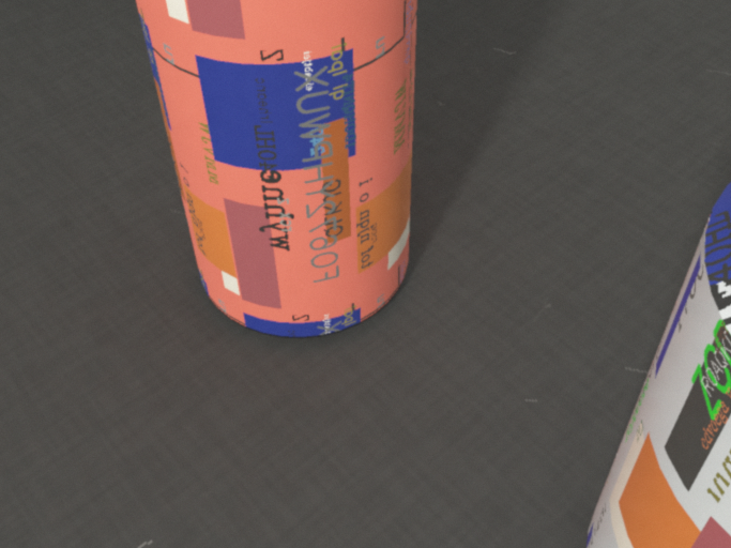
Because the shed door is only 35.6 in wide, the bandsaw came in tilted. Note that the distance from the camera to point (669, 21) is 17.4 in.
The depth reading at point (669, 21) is 17.4 in.
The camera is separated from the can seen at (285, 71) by 8.7 in.
